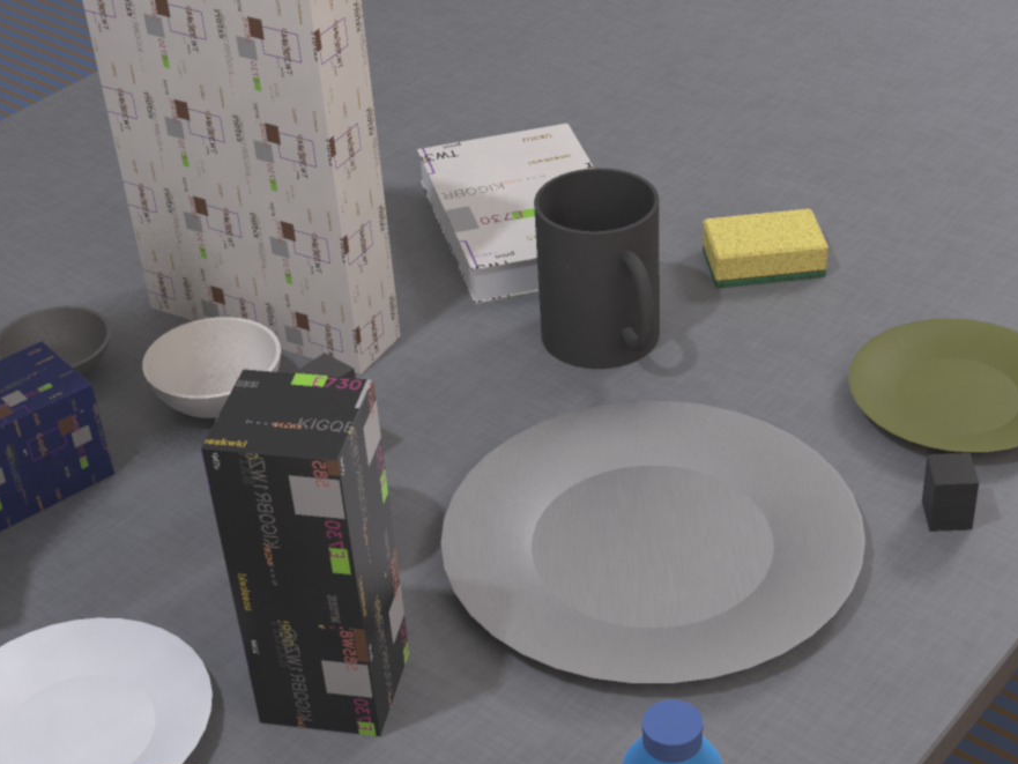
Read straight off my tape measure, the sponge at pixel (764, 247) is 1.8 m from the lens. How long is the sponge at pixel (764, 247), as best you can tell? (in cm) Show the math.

Distance = 180.0 cm (your figure)
Opposite edges: (704, 254), (825, 242)
Apparent span = sqrt((825 - 704)^2 + (254 - 242)^2) = 122 px
Focal length ≈ 1810 px
Physical span = distance * apparent span / focal length = 180.0 * 122 / 1810 = 12.1 cm
